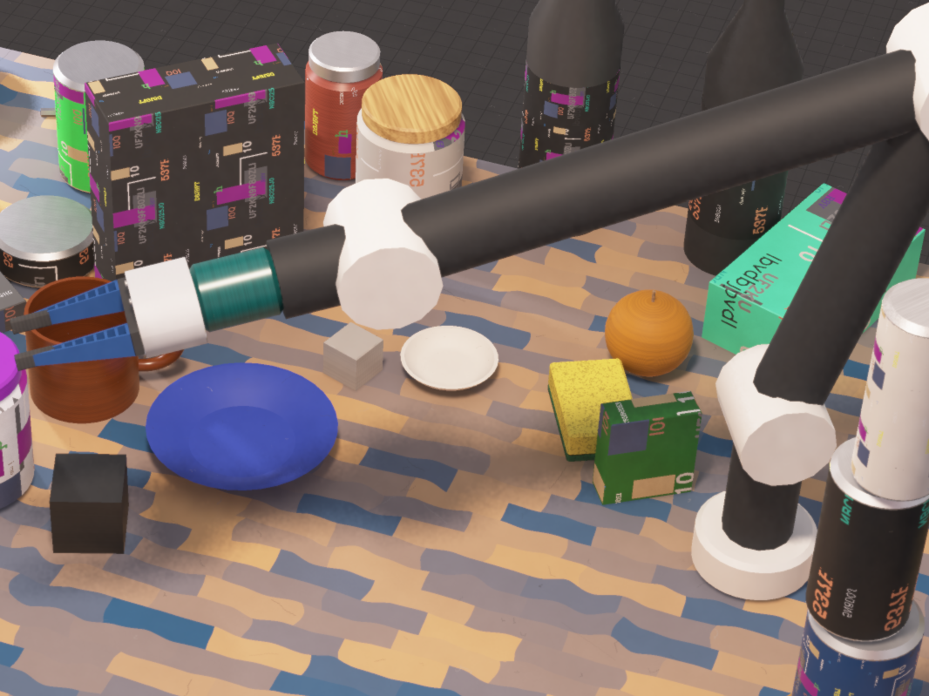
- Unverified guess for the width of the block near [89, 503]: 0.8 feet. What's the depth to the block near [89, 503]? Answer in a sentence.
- The camera sees the block near [89, 503] at a depth of 6 feet.
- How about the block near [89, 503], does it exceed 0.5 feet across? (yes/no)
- no
